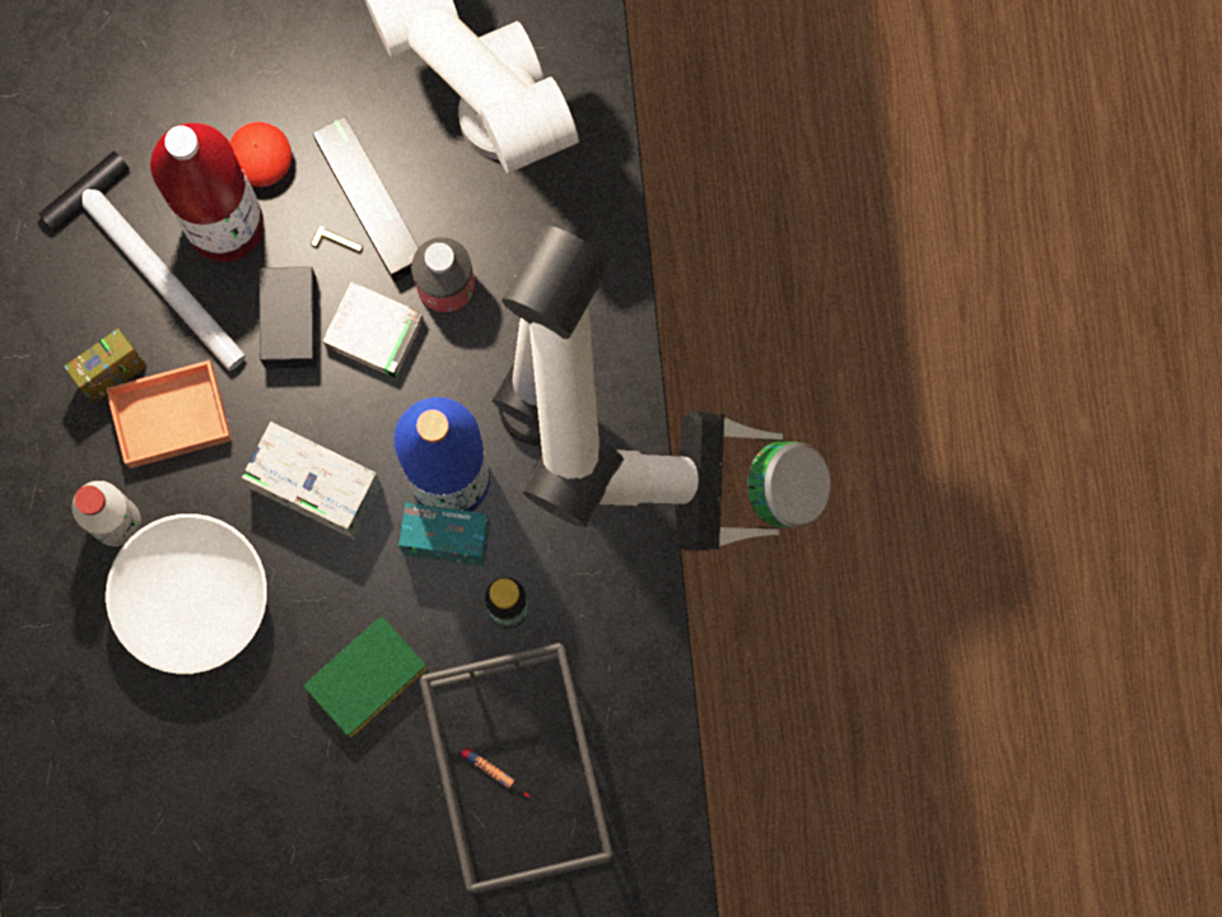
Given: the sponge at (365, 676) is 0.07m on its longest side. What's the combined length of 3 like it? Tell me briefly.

Going by the figure you gave, it's 0.21m.

